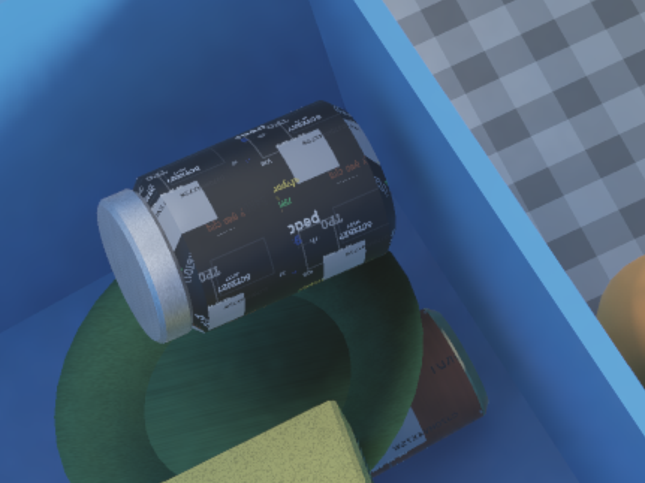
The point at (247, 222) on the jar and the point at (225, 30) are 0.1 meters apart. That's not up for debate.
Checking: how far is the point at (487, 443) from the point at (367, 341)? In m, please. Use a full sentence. The straight-line distance between the point at (487, 443) and the point at (367, 341) is 0.07 meters.
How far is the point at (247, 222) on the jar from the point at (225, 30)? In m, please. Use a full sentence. The direct distance between the point at (247, 222) on the jar and the point at (225, 30) works out to 0.1 meters.
